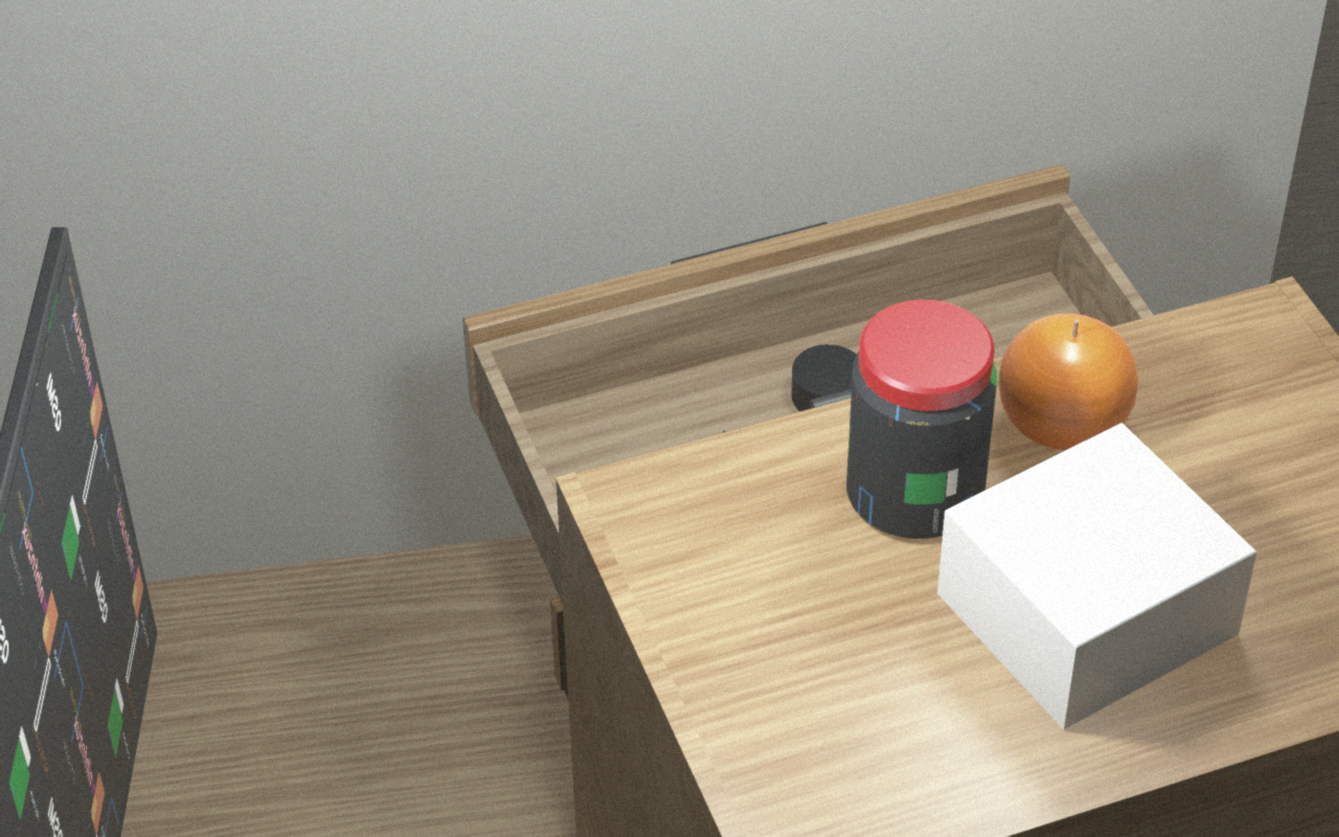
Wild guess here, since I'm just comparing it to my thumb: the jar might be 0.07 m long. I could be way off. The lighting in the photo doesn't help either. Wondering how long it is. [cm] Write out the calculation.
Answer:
Distance ≈ 131.5 cm
Edges: (908, 538), (932, 300)
Apparent size = √((932 - 908)² + (538 - 300)²) = 239 px
Focal length ≈ 2750 px
Physical size = distance · apparent size / focal length = 131.5 · 239 / 2750 = 11.4 cm
